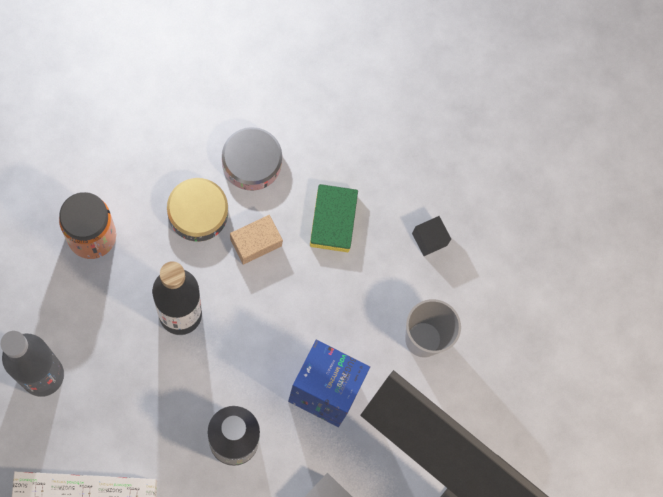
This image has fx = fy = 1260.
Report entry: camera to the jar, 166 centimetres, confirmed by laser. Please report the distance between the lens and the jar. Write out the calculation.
Distance ≈ 166.0 cm (from the question)
Answer: 166.0 cm
